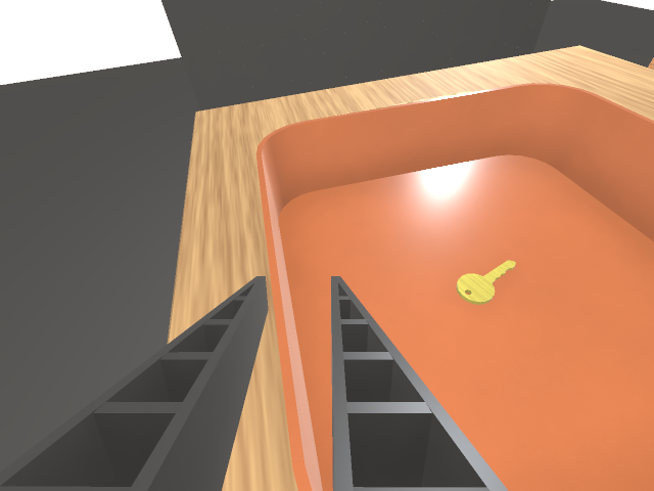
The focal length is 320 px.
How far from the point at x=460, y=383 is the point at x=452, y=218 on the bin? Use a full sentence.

Between the point at x=452, y=218 on the bin and the point at x=460, y=383, the distance is 13.8 centimeters.

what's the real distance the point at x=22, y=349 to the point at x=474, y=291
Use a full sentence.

From the point at x=22, y=349 to the point at x=474, y=291 it is 164.2 centimeters.

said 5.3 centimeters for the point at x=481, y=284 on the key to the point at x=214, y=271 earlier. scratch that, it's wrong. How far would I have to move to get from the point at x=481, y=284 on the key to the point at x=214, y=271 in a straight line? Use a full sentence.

As the crow flies, the point at x=481, y=284 on the key to the point at x=214, y=271 is 19.7 centimeters.

